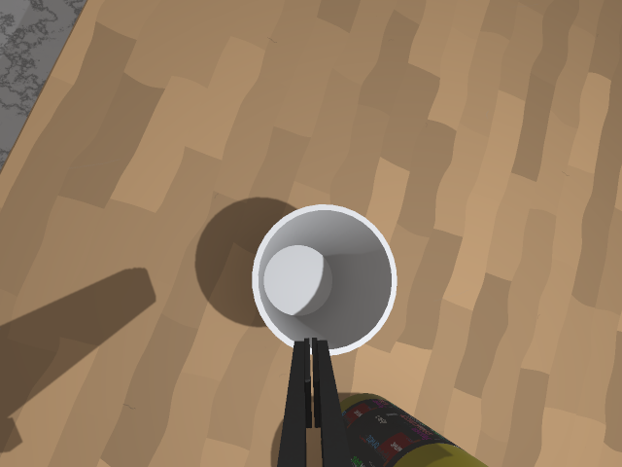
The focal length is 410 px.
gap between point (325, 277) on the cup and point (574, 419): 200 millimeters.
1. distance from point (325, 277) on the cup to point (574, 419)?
200 millimeters.
